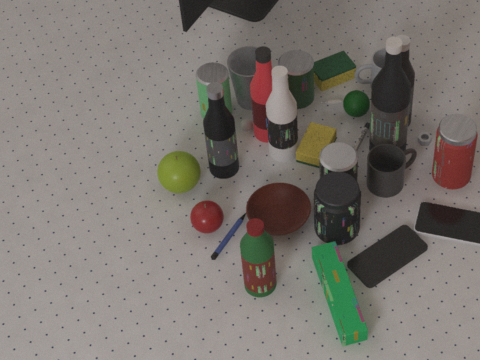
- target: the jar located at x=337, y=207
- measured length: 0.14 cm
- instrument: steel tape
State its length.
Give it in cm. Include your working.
0.14 cm can't be right, so I'll go by the picture.
Depth ≈ 196.7 cm
Edge pixels: (337, 171), (337, 244)
Span in the image = 244 − 171 = 73 px
Focal length ≈ 1050 px
Actual span = depth × span in the image ÷ focal length = 196.7 × 73 ÷ 1050 = 13.7 cm
